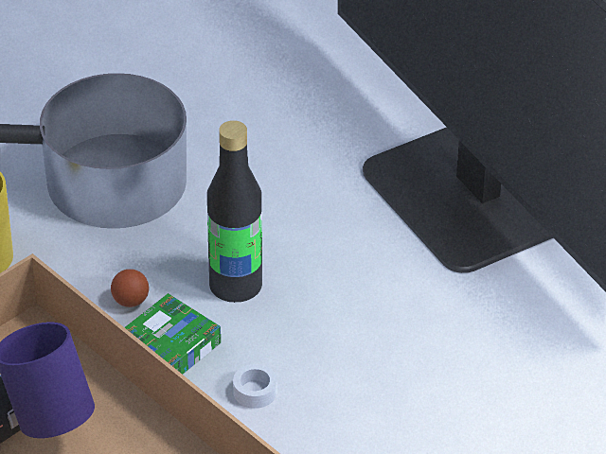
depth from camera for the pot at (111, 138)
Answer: 2.8 meters.
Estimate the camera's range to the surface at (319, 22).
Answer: 2.97 meters.
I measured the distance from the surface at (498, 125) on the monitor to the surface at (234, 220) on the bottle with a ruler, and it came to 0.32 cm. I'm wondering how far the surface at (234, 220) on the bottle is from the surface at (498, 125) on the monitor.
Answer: About 0.32 meters, going by the photo. Is 0.32 cm a typo?
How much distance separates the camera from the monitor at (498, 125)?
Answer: 2.59 meters.
